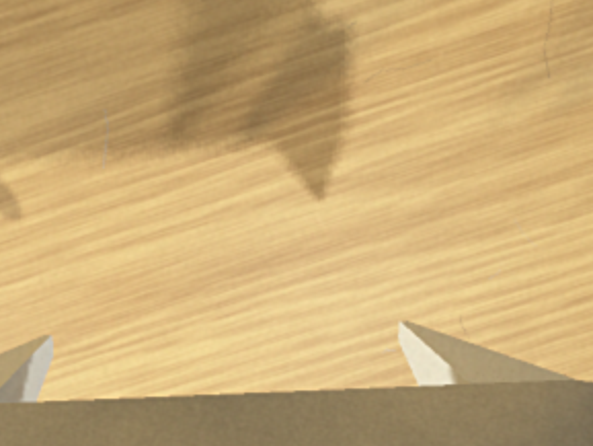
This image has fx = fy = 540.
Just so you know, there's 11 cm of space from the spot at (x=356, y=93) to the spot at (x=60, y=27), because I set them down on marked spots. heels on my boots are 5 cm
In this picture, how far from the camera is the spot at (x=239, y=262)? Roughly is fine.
about 22 cm
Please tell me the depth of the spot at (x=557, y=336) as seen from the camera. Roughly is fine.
about 25 cm
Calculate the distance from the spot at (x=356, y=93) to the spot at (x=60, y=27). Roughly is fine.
11 cm
